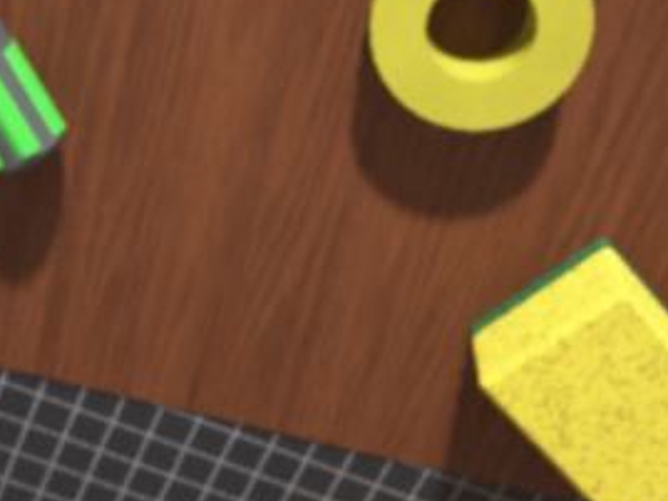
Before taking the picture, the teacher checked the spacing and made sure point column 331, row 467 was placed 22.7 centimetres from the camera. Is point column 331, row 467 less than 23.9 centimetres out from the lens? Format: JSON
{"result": true}
